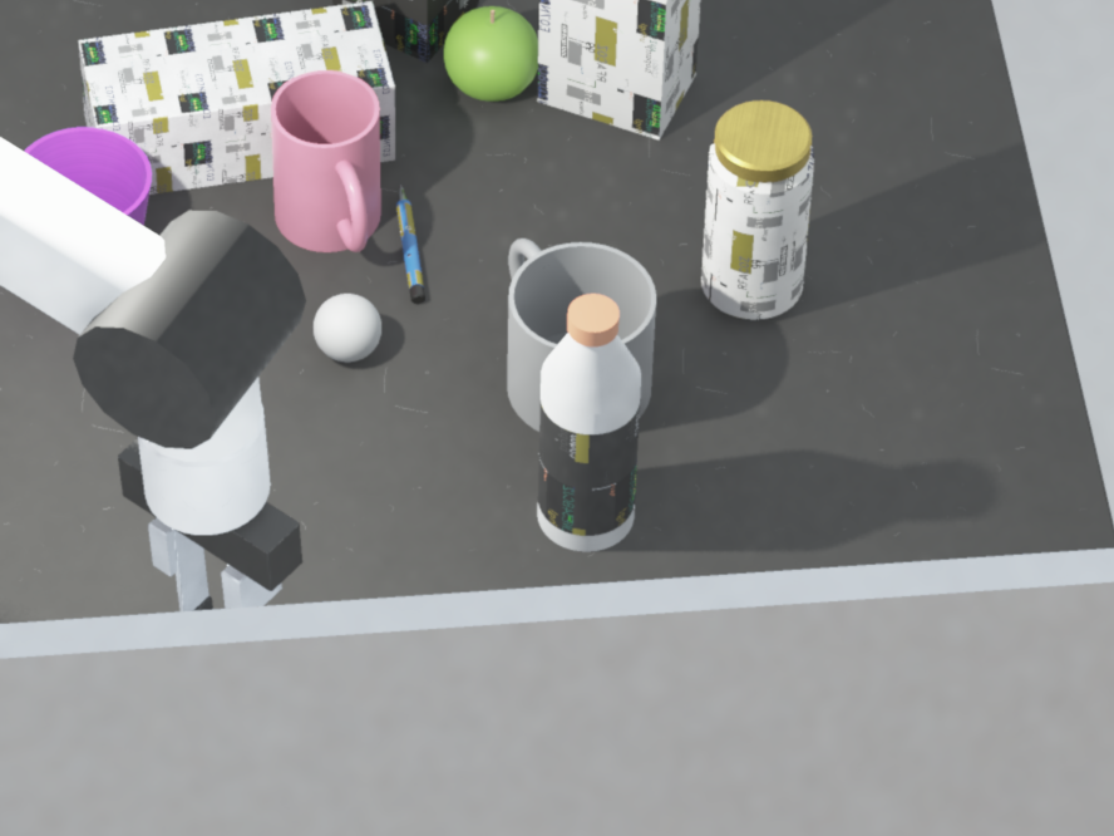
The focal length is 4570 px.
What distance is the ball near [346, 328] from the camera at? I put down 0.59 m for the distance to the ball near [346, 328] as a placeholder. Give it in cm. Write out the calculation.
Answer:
Physical size ≈ 4.1 cm
Edge pixels: (314, 327), (380, 327)
Apparent size = 380 - 314 = 66 px
Depth = focal length * physical size / apparent size = 4570 * 4.1 / 66 = 283.9 cm
